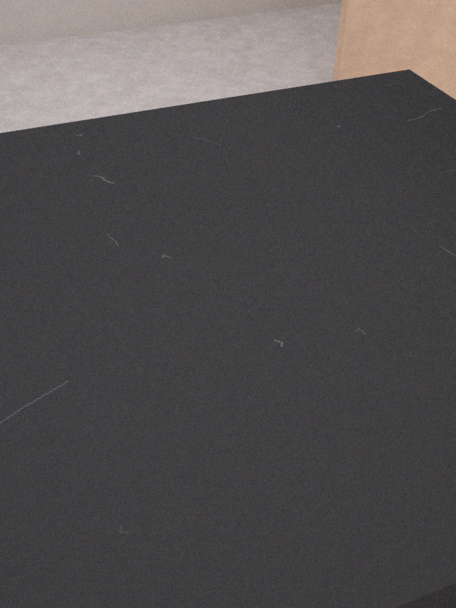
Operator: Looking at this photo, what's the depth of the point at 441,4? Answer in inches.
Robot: Approximately 78.1 inches
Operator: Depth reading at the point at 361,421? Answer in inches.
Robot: Approximately 5.3 inches
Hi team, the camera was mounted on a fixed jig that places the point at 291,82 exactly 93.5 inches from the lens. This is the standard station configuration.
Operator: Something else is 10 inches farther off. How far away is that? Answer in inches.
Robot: 103.5 inches
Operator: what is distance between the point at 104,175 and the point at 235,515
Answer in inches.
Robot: Approximately 5 inches
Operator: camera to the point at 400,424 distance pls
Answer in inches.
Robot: Approximately 5.3 inches
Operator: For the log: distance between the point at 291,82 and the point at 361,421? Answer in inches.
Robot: Approximately 94.7 inches
